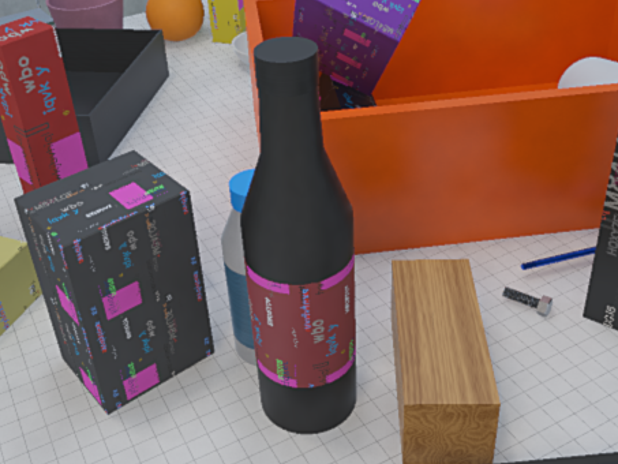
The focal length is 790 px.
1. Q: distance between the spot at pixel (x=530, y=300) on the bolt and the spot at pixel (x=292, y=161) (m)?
0.25 metres.
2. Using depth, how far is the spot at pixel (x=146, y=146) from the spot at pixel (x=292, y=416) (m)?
0.38 metres.
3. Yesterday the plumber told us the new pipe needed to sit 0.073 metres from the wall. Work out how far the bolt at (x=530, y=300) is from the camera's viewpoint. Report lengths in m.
0.55 metres.
